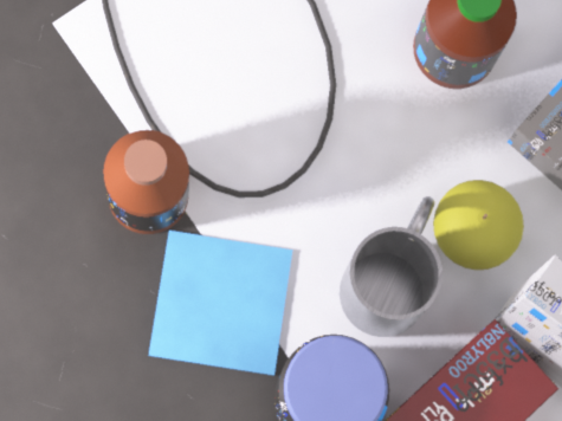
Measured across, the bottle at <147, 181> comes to 0.06 m.
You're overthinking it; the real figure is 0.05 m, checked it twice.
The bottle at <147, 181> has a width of 0.05 m.
